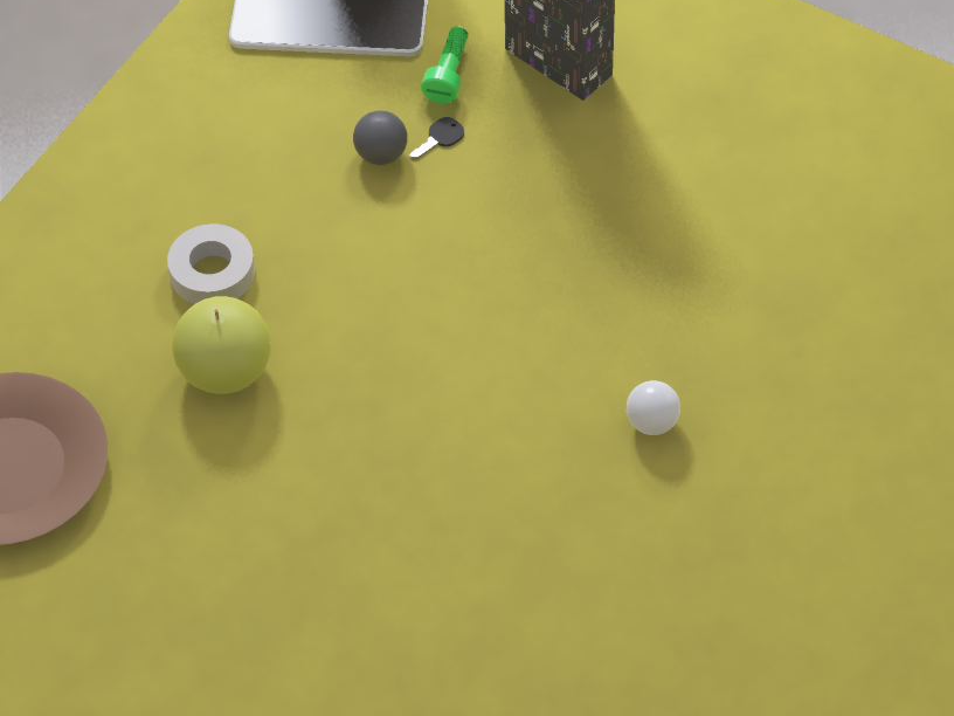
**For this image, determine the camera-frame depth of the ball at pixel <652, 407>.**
roughly 2.04 m

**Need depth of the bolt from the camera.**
roughly 2.24 m

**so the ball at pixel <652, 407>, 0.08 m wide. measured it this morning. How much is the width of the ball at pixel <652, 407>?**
0.08 m

